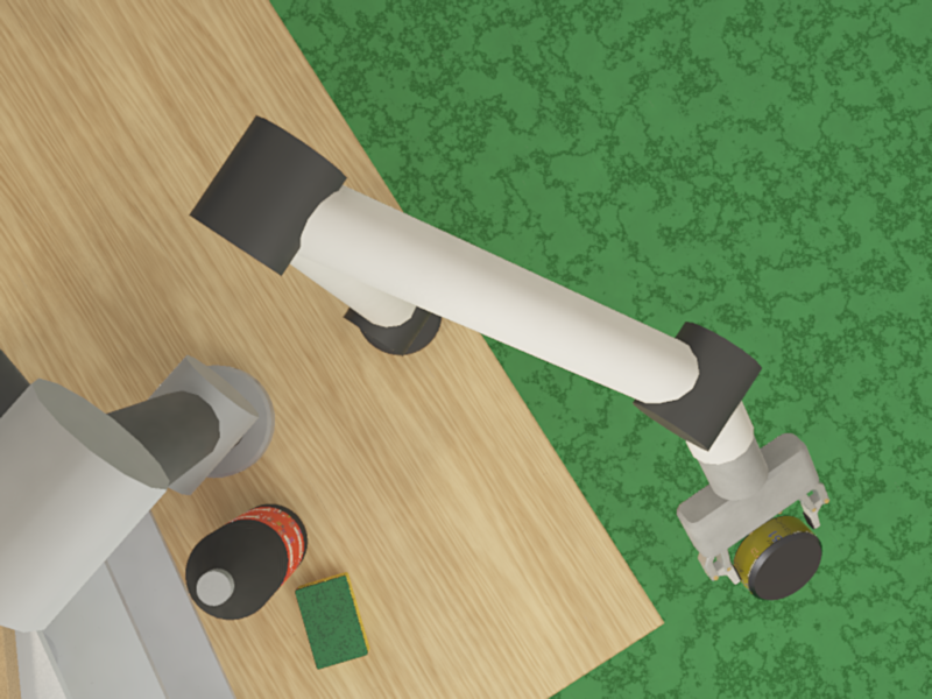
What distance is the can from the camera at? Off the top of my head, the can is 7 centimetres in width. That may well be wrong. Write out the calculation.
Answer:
Physical size ≈ 8.1 cm
Edge pixels: (745, 585), (810, 531)
Apparent size = √((810 − 745)² + (585 − 531)²) = 85 px
Focal length ≈ 1120 px
Depth = focal length × physical size / apparent size = 1120 × 8.1 / 85 = 106.7 cm
